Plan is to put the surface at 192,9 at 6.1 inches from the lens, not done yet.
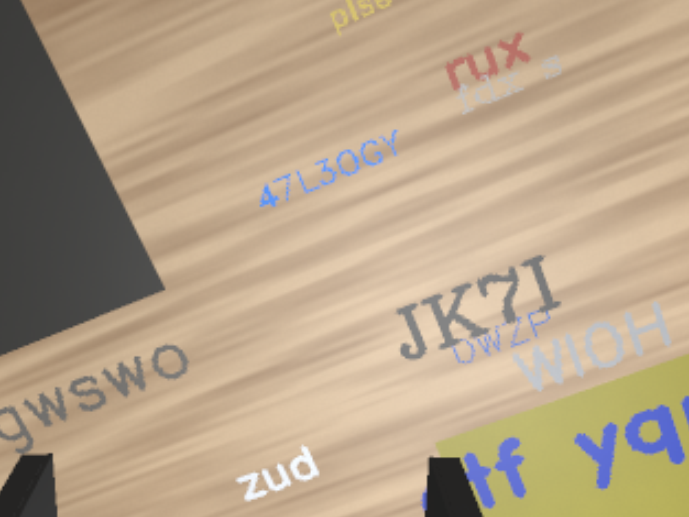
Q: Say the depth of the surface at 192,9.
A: The range from the camera to the surface at 192,9 is 7 inches.
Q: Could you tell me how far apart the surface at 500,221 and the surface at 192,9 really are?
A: The straight-line distance between the surface at 500,221 and the surface at 192,9 is 3.7 inches.
